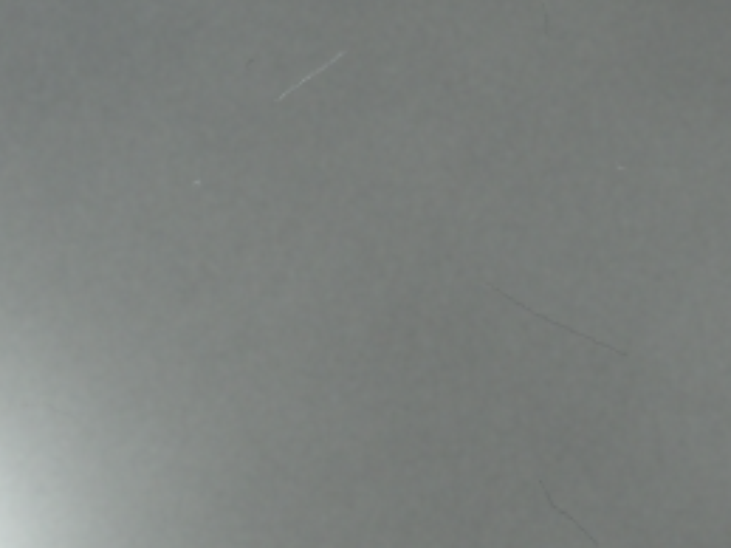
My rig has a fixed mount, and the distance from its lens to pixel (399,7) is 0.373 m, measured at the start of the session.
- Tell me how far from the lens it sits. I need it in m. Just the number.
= 0.373
